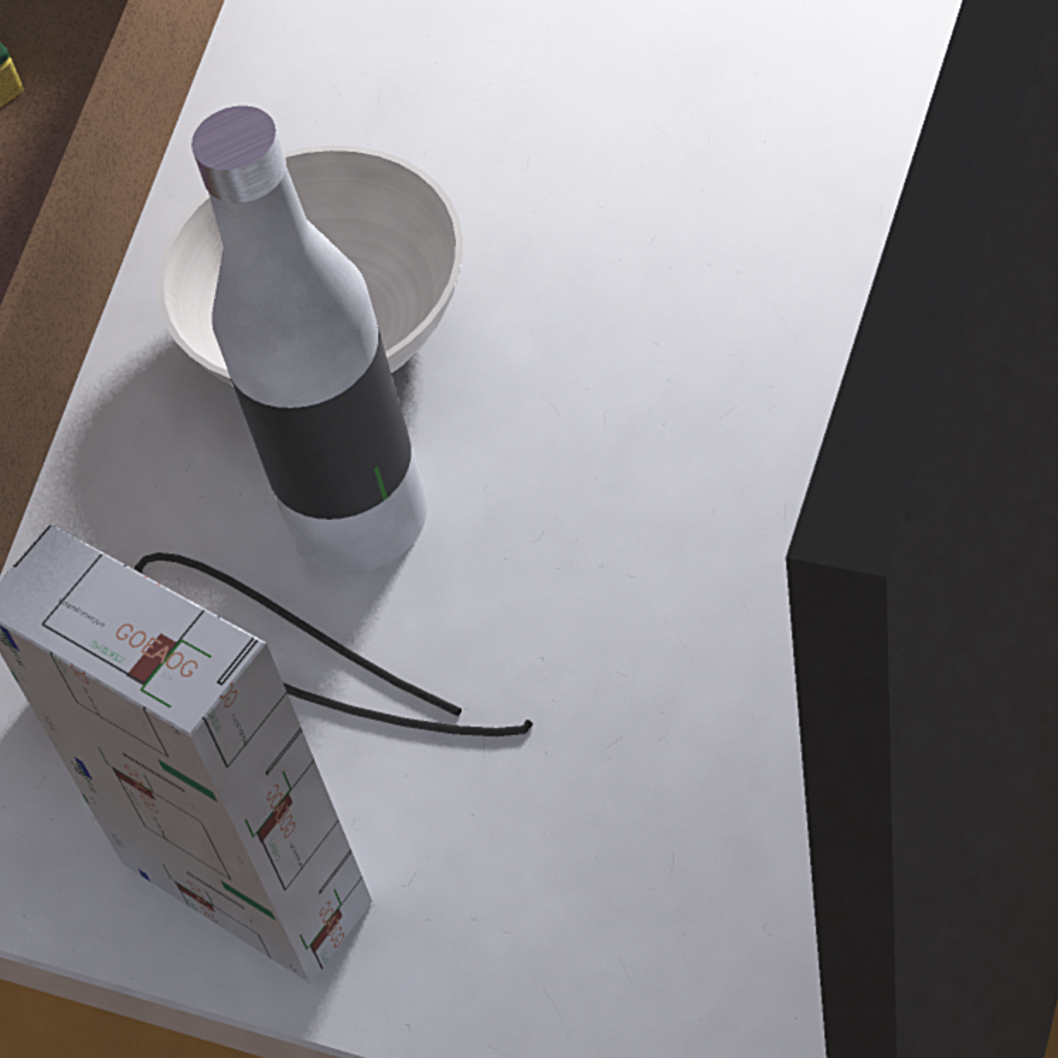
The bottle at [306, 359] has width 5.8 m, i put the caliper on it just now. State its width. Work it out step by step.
5.8 m can't be right, so I'll go by the picture.
Distance from the camera ≈ 90.5 cm
Opposite edges: (227, 365), (373, 311)
Apparent size = √((373 - 227)² + (365 - 311)²) = 156 px
Focal length ≈ 2430 px
Real size = distance from the camera · apparent size / focal length = 90.5 · 156 / 2430 = 5.8 cm
